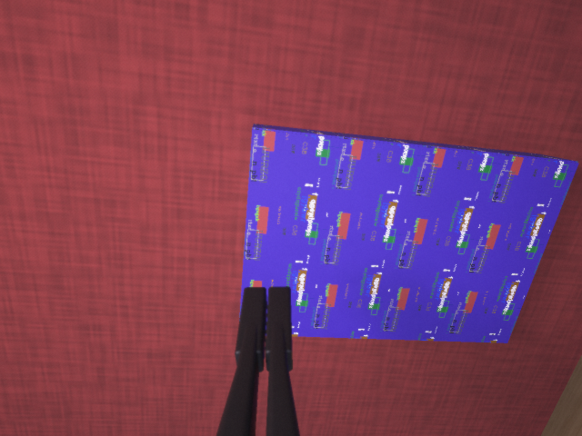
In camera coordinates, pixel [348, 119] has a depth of 8.9 inches.
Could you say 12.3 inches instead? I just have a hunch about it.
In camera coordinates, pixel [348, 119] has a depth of 8.9 inches.
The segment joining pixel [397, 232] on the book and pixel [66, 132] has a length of 9 inches.
